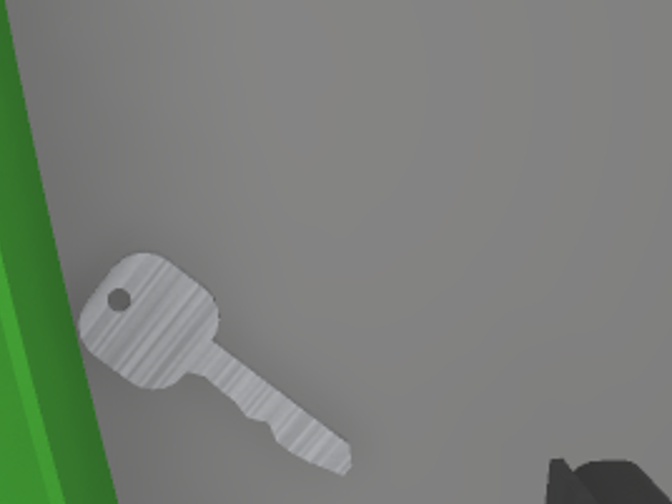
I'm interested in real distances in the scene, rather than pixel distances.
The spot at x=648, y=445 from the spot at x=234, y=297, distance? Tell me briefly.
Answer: About 8.4 cm apart.
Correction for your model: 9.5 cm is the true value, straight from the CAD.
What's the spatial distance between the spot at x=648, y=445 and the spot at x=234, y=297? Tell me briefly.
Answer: Straight line: 9.5 cm.
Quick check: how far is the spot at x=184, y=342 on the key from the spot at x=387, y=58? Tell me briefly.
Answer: 6.6 cm
